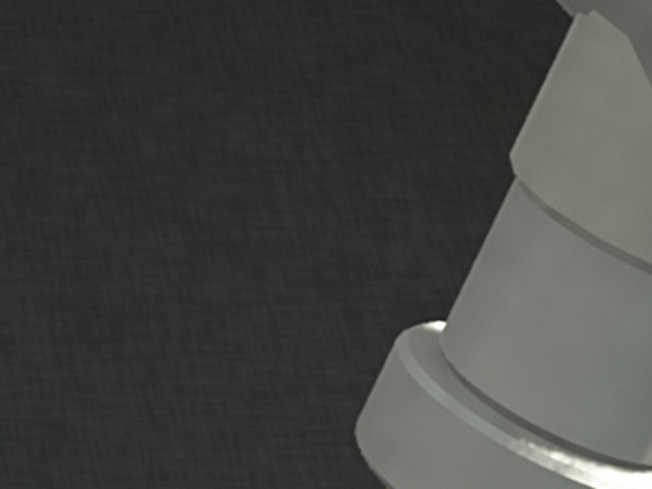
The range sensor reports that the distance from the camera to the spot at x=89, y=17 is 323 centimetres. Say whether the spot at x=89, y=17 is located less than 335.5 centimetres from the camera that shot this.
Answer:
Yes.
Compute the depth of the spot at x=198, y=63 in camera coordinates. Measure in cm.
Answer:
The depth is 319 centimetres.
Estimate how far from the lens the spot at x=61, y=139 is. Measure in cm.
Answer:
305 centimetres from the camera.
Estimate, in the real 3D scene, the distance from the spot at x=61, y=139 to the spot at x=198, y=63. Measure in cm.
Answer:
It comes to 19.8 centimetres.
